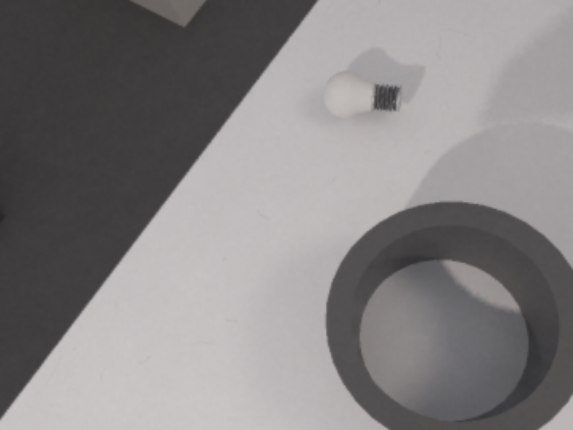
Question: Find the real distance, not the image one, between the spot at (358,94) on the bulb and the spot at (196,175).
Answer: Straight line: 101 mm.

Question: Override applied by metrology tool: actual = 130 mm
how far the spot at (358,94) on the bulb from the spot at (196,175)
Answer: I get 130 mm.

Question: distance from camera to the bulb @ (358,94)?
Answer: The camera is 350 mm from the bulb @ (358,94).

